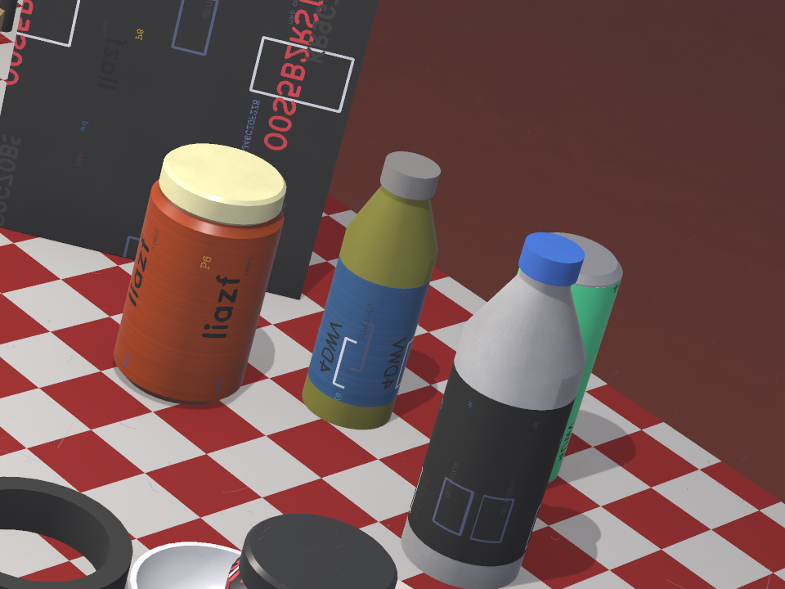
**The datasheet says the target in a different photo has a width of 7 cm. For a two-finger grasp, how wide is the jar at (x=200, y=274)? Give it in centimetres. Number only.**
7

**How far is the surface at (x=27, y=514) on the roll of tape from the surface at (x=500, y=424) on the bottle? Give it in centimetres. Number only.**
24

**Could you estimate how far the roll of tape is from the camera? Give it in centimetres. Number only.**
140

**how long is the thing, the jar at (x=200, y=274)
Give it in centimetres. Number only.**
14

